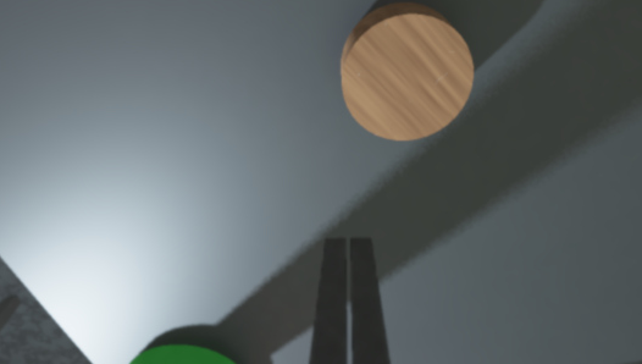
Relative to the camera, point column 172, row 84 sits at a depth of 23 centimeters.
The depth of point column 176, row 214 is 27 centimeters.
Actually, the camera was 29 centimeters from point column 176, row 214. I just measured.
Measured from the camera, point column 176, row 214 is 29 centimeters away.
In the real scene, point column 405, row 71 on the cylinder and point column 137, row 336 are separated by 28 centimeters, point to point.
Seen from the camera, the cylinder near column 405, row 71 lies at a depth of 21 centimeters.
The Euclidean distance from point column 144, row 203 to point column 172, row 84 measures 8 centimeters.
